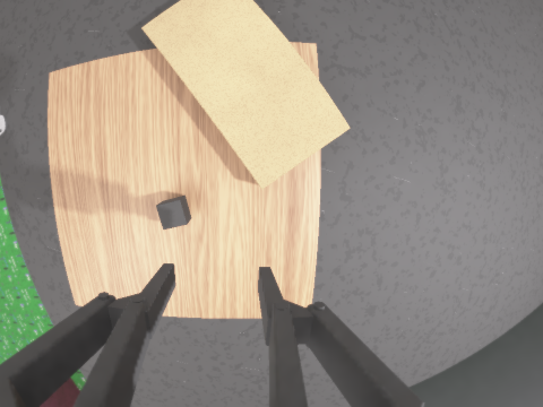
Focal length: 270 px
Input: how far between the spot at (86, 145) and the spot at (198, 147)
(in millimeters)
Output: 110
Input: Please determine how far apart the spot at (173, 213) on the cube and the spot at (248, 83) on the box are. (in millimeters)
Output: 116
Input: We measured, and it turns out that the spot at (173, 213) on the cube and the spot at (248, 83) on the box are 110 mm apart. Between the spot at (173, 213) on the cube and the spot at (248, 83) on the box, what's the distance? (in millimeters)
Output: 110
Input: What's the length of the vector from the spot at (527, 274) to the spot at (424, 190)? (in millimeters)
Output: 311
